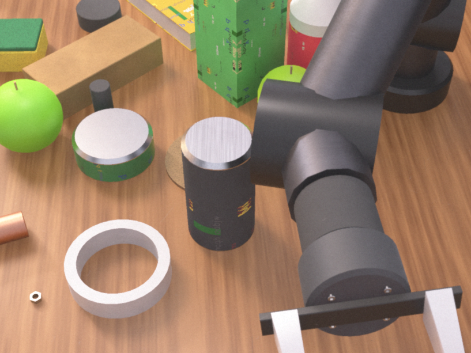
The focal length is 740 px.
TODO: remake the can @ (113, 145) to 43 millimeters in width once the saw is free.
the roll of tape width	95 millimeters
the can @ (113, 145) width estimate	83 millimeters
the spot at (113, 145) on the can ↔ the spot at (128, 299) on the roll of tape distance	186 millimeters
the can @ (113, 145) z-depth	765 millimeters
